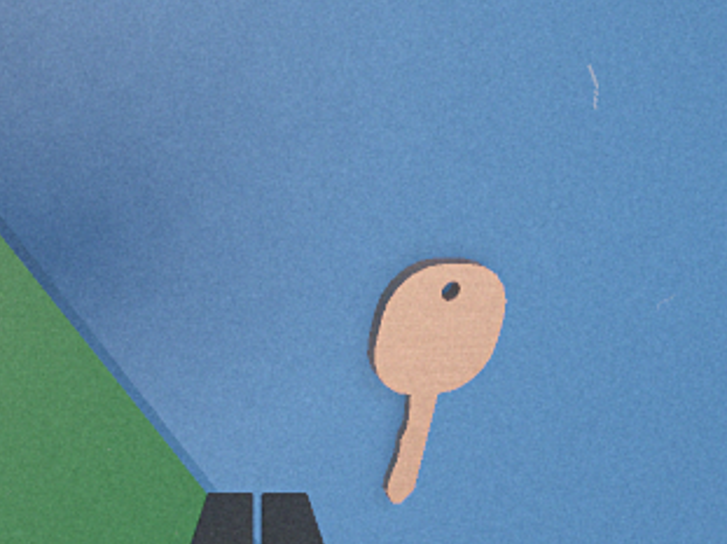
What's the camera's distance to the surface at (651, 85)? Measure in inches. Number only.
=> 9
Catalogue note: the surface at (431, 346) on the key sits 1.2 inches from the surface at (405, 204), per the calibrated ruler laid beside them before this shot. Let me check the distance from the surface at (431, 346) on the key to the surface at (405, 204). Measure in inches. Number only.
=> 1.2
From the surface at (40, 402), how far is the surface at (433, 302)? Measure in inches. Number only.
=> 33.8
